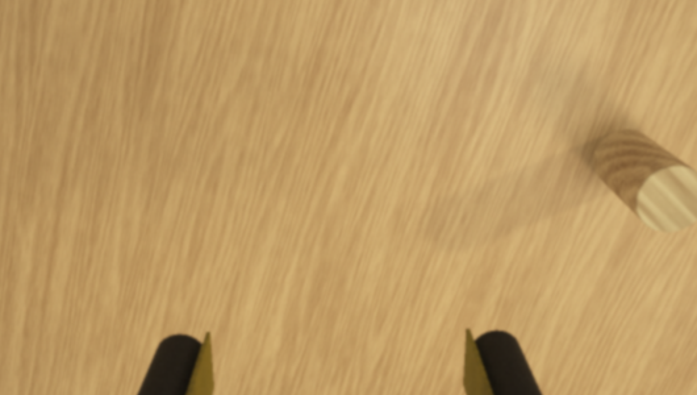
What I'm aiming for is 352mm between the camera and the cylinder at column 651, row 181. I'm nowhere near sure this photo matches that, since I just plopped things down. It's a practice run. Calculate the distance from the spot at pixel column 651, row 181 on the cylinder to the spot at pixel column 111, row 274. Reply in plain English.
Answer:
Going straight from the spot at pixel column 651, row 181 on the cylinder to the spot at pixel column 111, row 274 covers 263mm.
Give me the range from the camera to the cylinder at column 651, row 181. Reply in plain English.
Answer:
The camera sees the cylinder at column 651, row 181 at a depth of 284mm.
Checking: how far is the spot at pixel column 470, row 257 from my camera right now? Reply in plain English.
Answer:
The camera is separated from the spot at pixel column 470, row 257 by 357mm.
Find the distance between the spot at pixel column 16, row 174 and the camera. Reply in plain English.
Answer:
The spot at pixel column 16, row 174 has a depth from the camera of 342mm.
